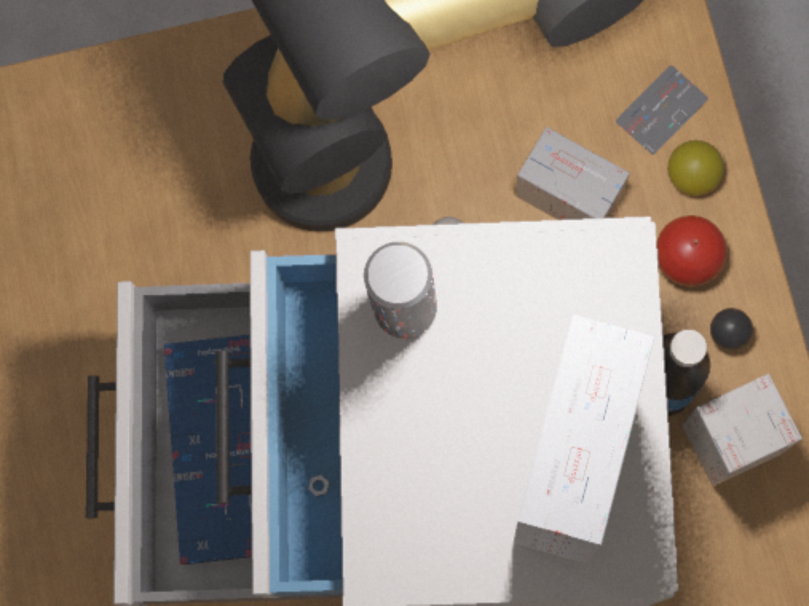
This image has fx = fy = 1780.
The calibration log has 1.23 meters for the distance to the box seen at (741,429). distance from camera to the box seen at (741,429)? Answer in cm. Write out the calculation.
Distance from the camera = 123.0 cm (from the question)
No estimate is needed, so the answer is 123.0 cm.
